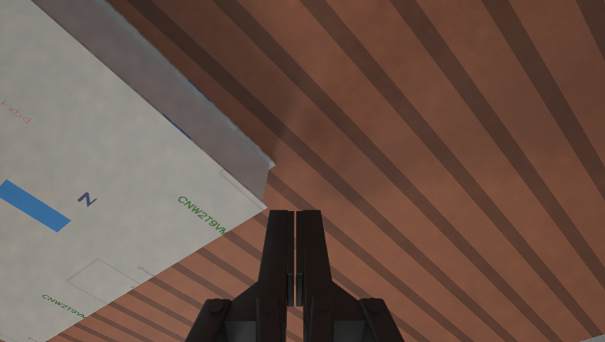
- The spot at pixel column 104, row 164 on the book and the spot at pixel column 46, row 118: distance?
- Around 2 centimeters.
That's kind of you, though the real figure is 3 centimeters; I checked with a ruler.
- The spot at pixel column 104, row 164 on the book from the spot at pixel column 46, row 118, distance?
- 3 centimeters.
